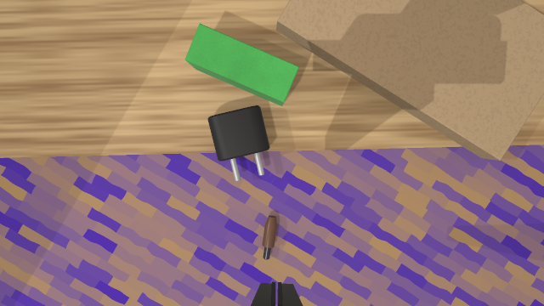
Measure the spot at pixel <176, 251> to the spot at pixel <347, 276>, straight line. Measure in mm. Approx. 143 mm.
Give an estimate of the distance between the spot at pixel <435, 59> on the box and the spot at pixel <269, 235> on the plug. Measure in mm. Approx. 181 mm.
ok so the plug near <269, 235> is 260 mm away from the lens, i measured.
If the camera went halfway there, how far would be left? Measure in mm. 130 mm.
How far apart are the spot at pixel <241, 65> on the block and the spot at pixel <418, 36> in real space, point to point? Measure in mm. Approx. 130 mm.
